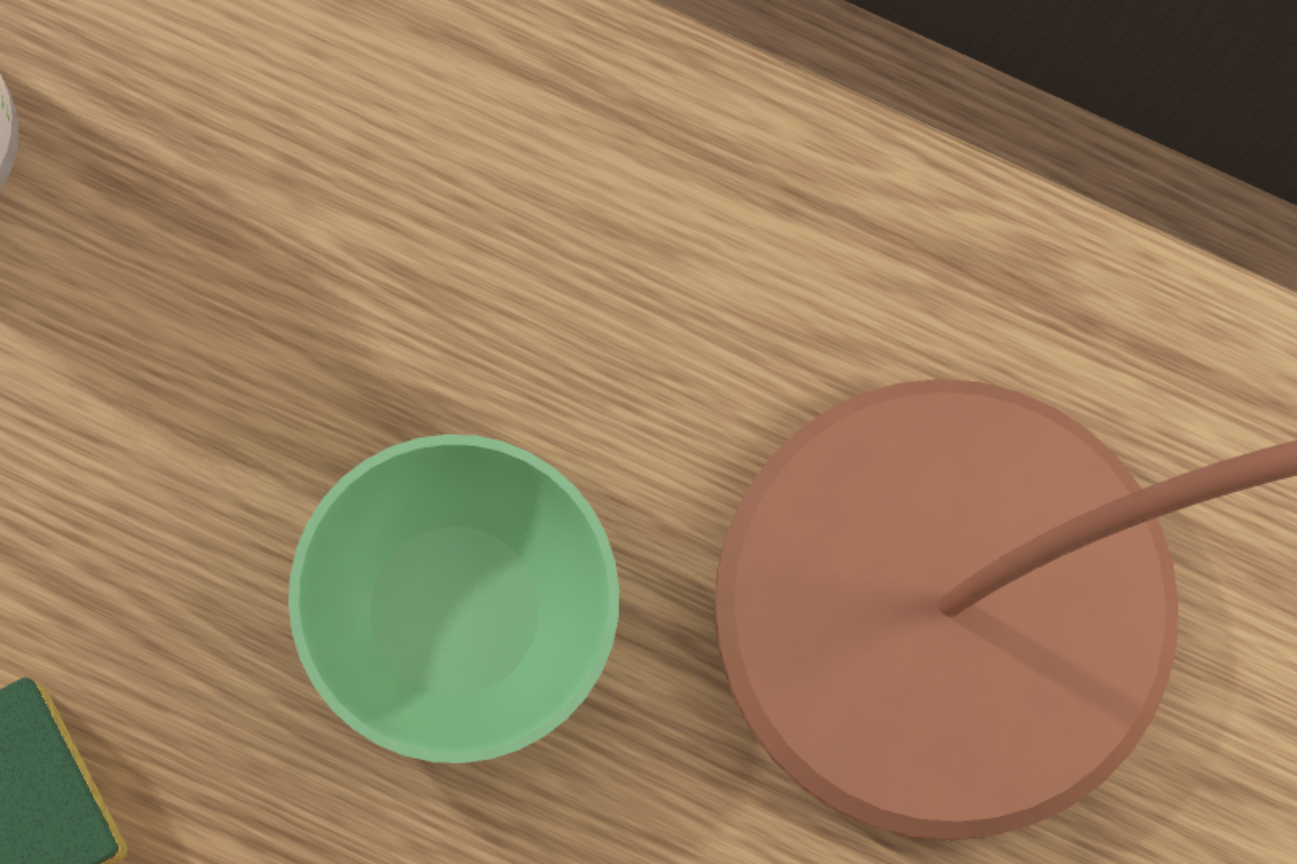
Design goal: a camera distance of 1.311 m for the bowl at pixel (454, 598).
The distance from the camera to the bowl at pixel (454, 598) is 0.941 m.
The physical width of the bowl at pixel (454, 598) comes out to 0.095 m.
